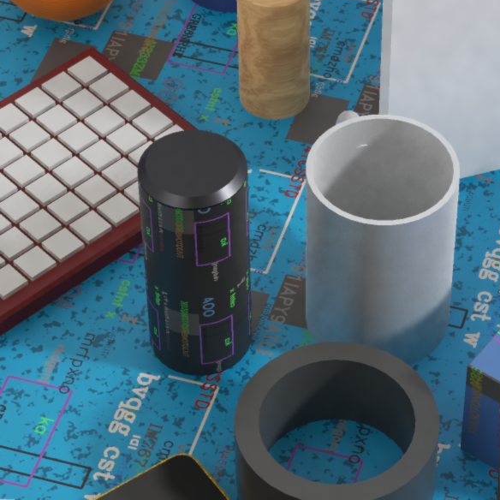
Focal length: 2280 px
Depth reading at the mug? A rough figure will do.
44 in
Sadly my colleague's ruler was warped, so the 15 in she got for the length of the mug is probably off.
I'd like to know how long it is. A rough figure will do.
5 in
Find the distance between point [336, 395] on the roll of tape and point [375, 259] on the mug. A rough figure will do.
3 in
